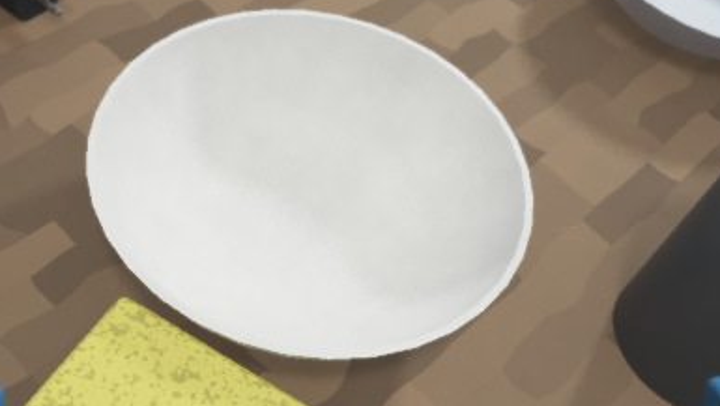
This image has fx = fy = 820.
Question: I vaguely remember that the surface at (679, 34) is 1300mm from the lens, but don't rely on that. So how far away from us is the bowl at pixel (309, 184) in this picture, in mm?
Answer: Approx. 378mm

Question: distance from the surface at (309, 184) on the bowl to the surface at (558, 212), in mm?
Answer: Approx. 122mm

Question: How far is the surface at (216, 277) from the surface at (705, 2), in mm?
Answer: Approx. 373mm

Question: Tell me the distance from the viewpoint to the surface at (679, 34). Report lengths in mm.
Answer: Approx. 461mm

